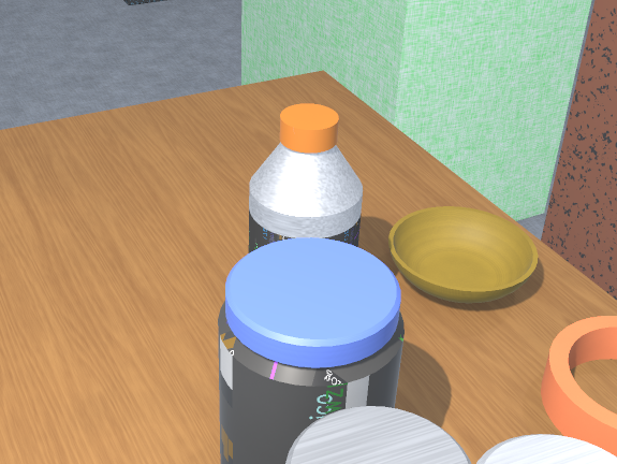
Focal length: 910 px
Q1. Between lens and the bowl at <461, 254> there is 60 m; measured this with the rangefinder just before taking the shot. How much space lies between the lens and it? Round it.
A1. I think there's been a mix-up: it looks like 60 cm, not 60 m.

